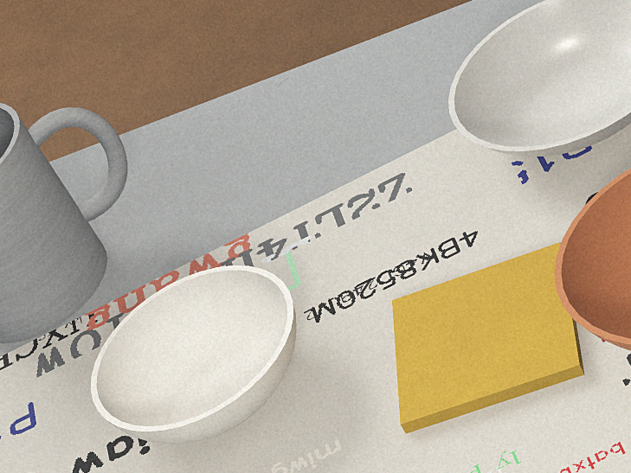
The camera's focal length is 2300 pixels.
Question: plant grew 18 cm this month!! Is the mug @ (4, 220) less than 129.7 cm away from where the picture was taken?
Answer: yes

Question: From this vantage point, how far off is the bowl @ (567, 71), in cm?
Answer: ~111.5 cm

